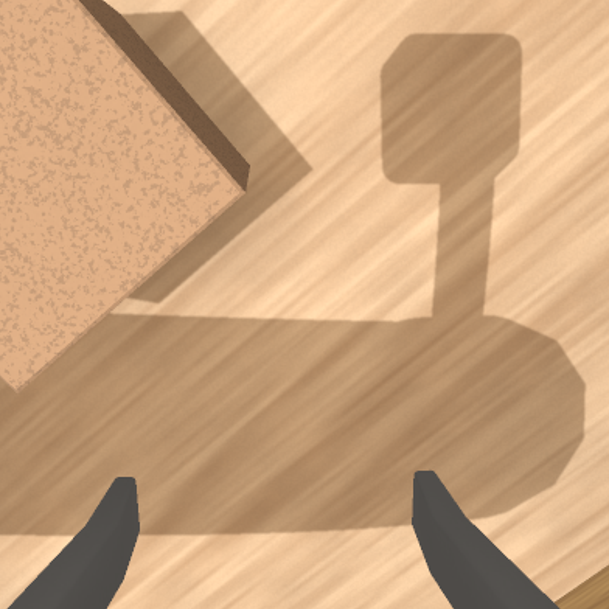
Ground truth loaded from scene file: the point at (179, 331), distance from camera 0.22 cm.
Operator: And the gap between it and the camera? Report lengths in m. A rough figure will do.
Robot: About 0.22 metres, going by the photo. Is 0.22 cm a typo?
